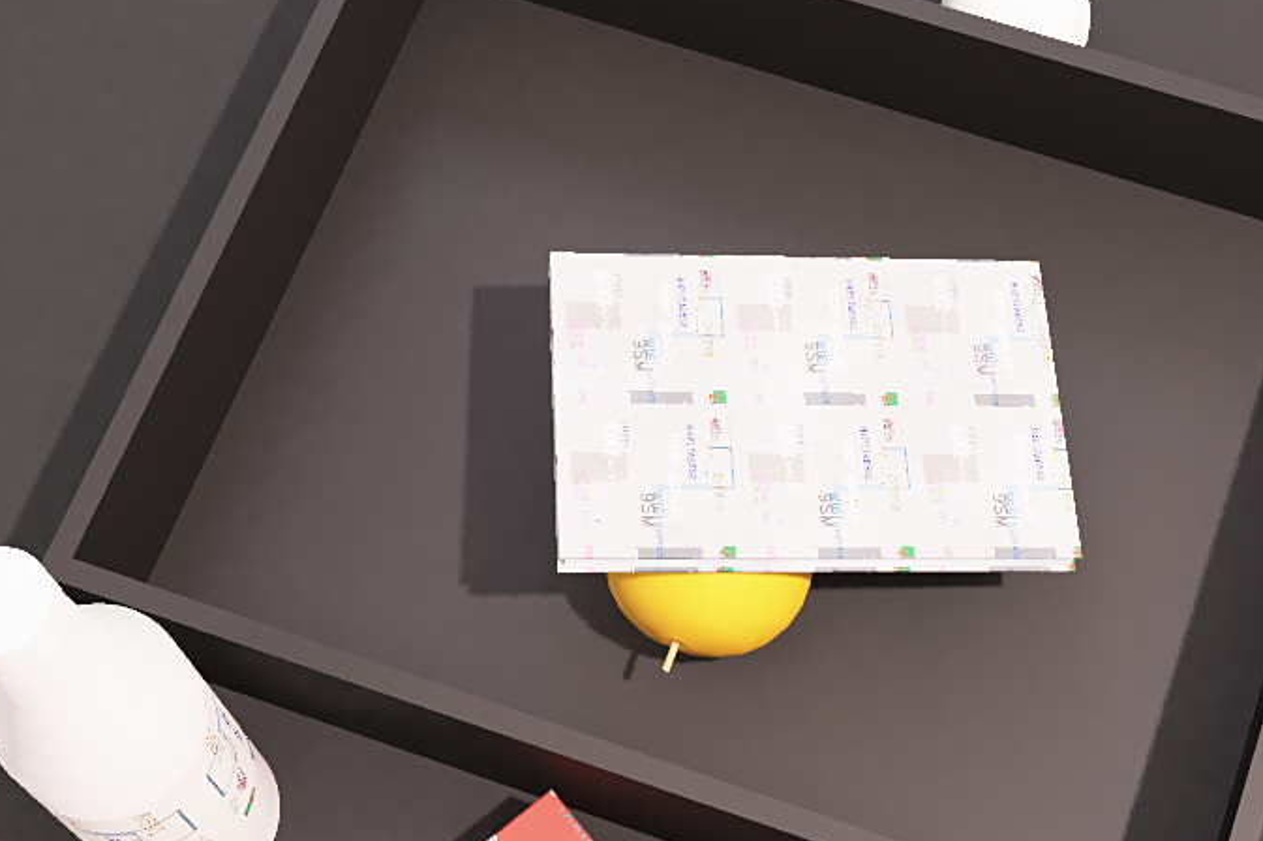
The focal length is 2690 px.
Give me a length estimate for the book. 17.1 cm
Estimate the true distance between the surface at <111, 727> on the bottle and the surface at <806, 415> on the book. 25.1 cm
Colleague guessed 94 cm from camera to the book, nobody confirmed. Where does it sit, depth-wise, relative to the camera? 89.8 cm
